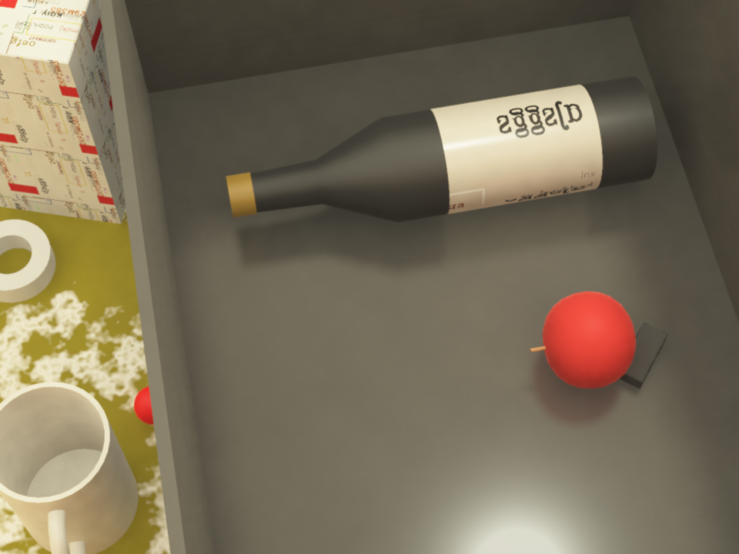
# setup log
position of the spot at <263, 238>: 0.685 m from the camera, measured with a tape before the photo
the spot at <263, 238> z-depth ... 0.685 m
